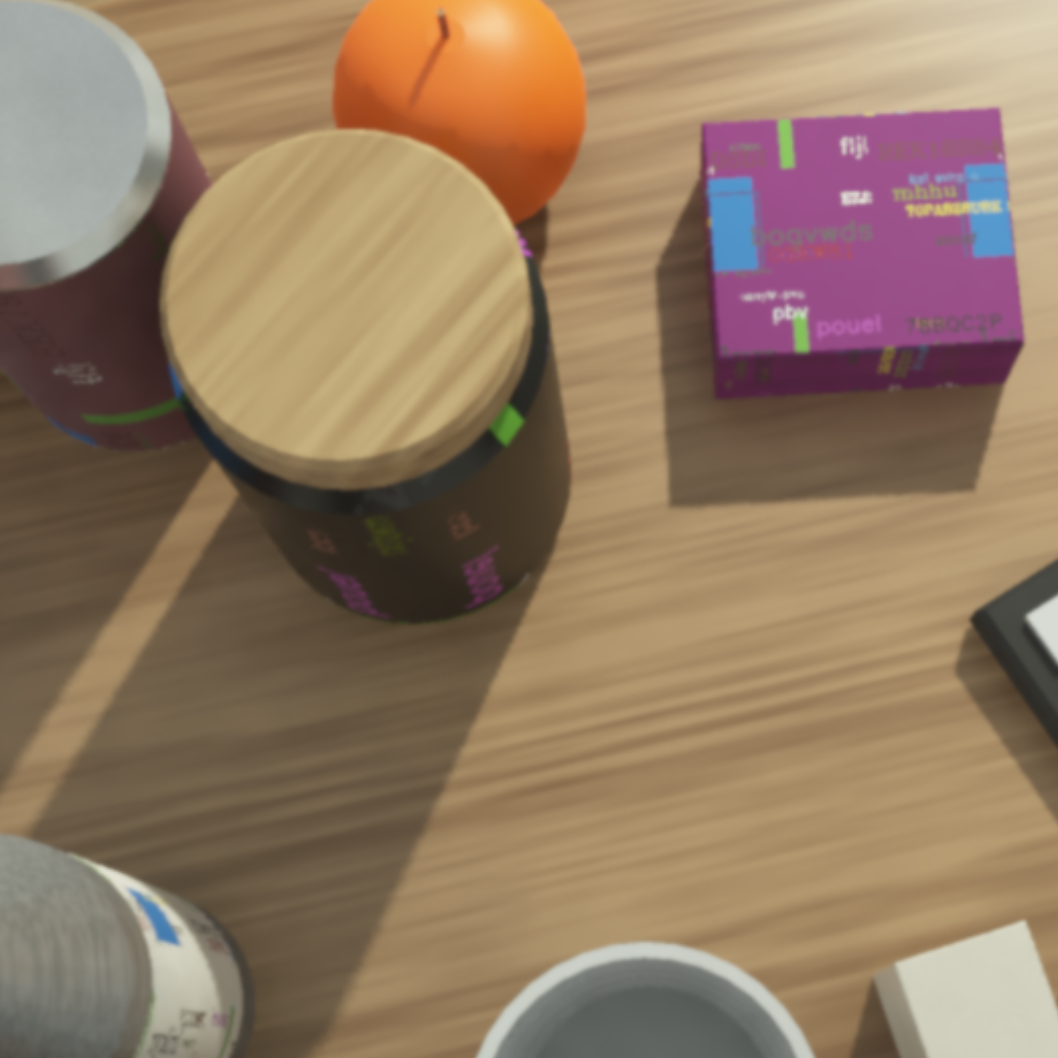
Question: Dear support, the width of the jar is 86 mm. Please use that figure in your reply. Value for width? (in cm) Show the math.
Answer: Physical size: about 8.6 cm (from the question)
No estimate is needed, so the answer is 8.6 cm.
